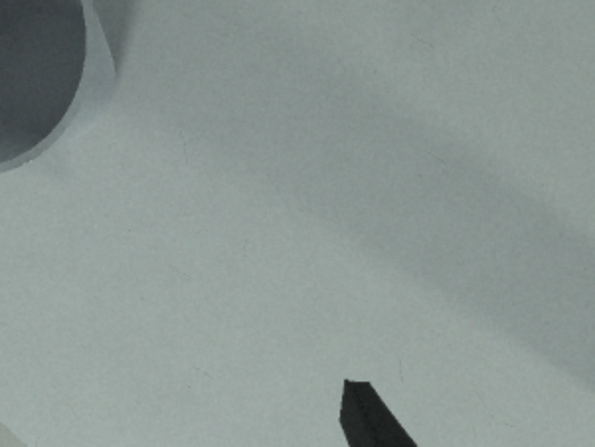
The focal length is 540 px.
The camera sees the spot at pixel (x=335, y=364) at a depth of 28cm.
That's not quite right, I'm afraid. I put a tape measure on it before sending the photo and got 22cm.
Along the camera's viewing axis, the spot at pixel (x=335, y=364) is 22cm out.
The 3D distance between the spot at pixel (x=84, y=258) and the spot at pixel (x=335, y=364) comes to 10.9cm.
